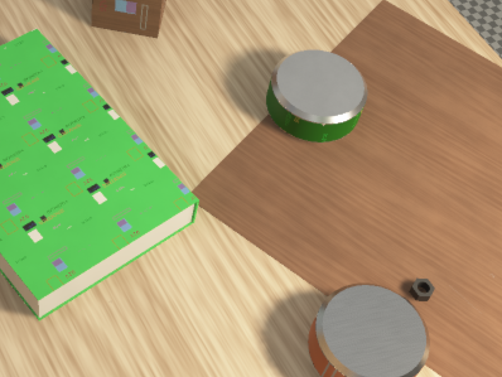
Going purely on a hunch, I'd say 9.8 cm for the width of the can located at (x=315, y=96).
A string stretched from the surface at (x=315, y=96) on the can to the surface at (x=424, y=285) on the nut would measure 18.6 cm.
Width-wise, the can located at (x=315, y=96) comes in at 8.1 cm.
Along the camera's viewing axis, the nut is 75.7 cm out.
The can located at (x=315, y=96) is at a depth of 81.7 cm.
